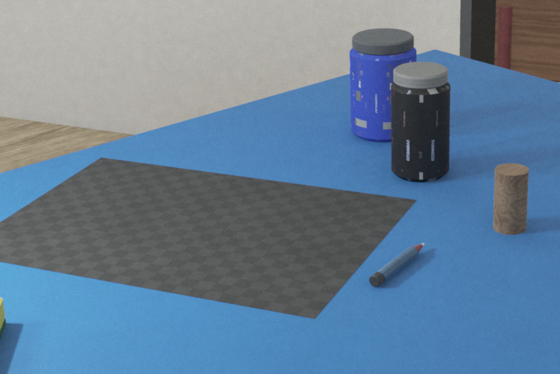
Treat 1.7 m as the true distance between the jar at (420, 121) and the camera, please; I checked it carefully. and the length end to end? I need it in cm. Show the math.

Distance from the camera = 170.0 cm, as given
Endpoints: (420, 61), (420, 181)
Size in pixels = 181 − 61 = 120 px
Focal length ≈ 1230 px
True size = distance from the camera × size in pixels ÷ focal length = 170.0 × 120 ÷ 1230 = 16.6 cm
